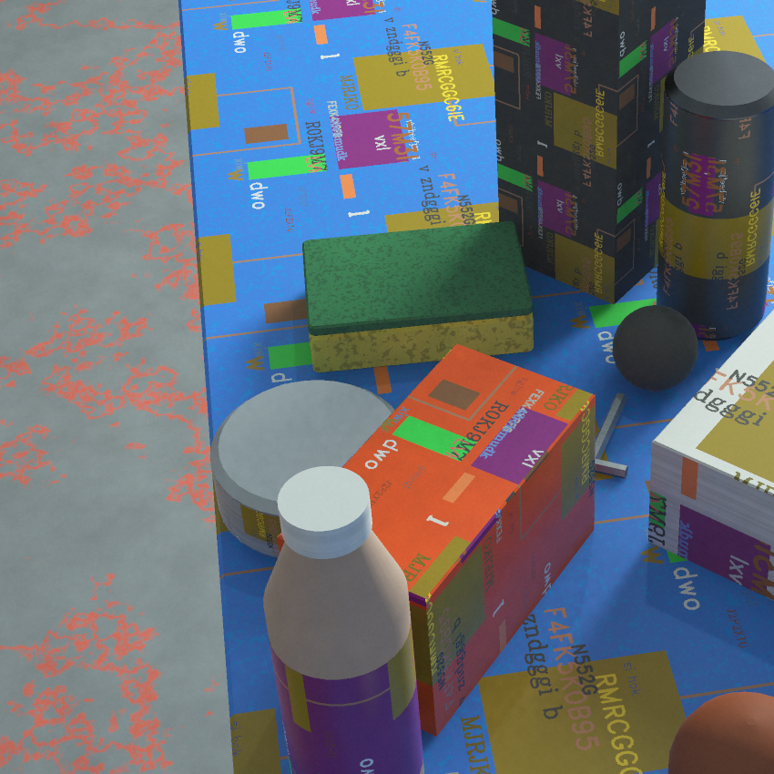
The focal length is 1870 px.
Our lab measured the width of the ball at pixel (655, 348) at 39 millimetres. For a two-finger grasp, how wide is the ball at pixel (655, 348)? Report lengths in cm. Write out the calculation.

Physical size ≈ 3.9 cm (your figure)
Answer: 3.9 cm
